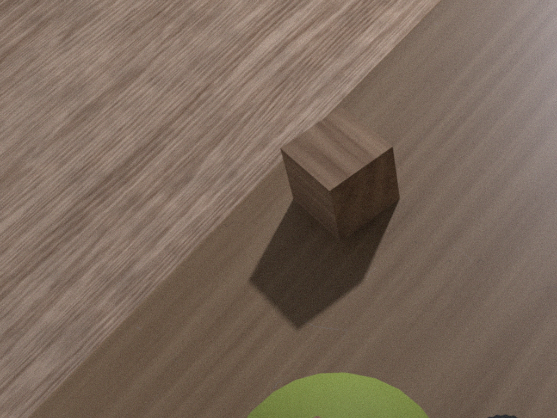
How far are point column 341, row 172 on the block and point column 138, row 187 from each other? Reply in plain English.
About 118.9 cm.

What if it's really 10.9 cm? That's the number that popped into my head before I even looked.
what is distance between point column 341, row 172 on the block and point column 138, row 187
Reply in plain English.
~118.9 cm

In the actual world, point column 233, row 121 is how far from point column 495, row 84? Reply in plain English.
Somewhere around 118.1 cm.

